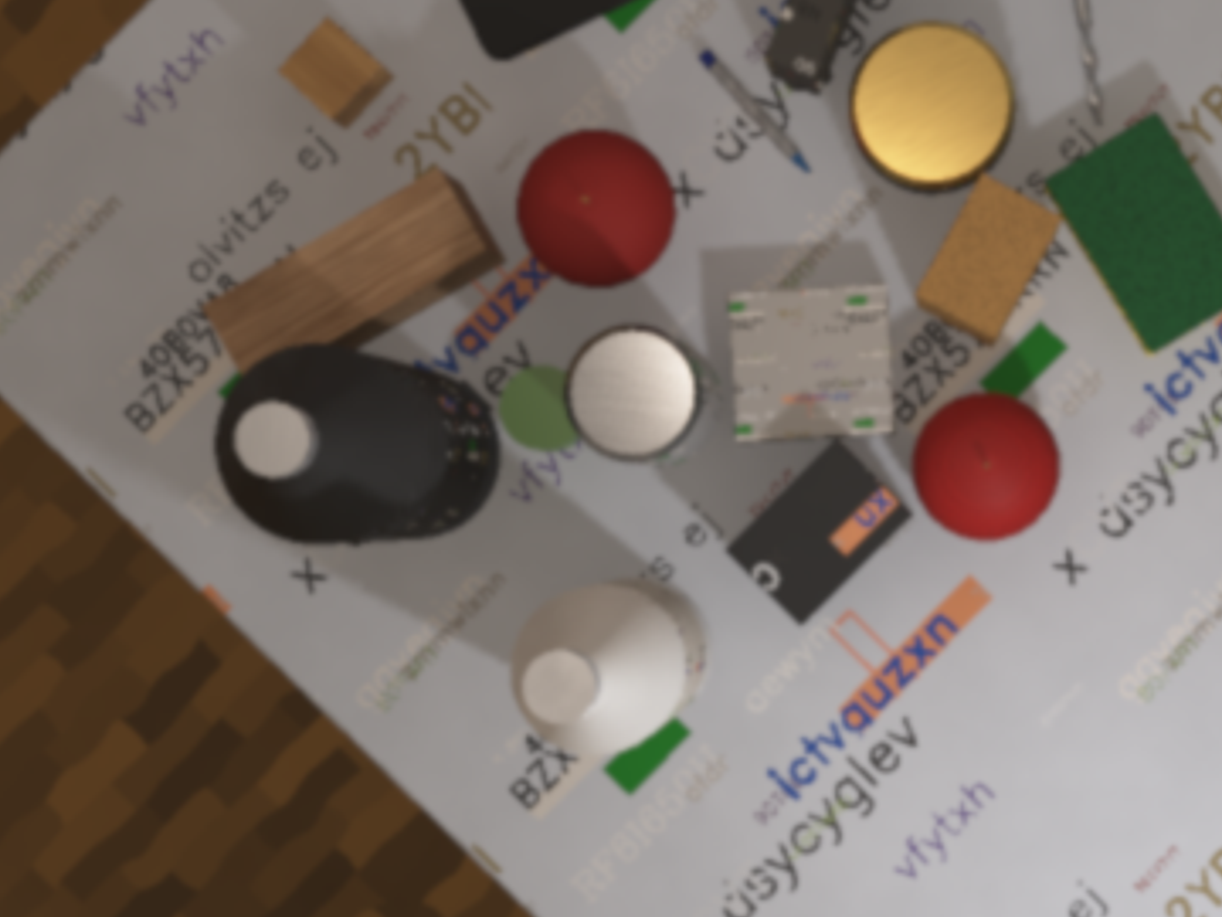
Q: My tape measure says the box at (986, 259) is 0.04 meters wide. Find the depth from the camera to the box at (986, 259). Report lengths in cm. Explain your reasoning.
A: Actual size ≈ 4.0 cm (from the question)
Edge pixels: (948, 239), (1025, 281)
Size in the image = √((1025 - 948)² + (281 - 239)²) = 88 px
Focal length ≈ 2840 px
Depth = focal length · actual size / size in the image = 2840 · 4.0 / 88 = 129.1 cm
